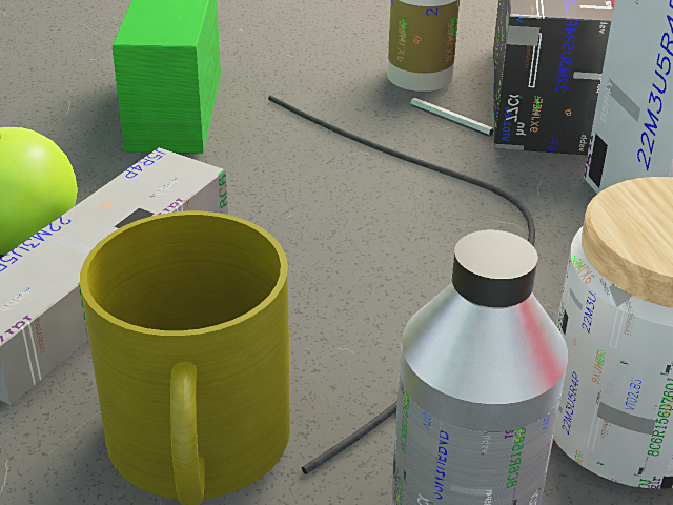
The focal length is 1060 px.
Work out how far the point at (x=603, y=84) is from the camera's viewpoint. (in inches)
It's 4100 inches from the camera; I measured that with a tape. It looks closer to 25.8 inches, so I'd double-check that 4100 inches.
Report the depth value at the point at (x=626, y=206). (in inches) 17.9 inches
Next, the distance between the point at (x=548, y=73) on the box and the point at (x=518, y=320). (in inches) 13.6 inches
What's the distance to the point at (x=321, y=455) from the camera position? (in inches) 19.4 inches
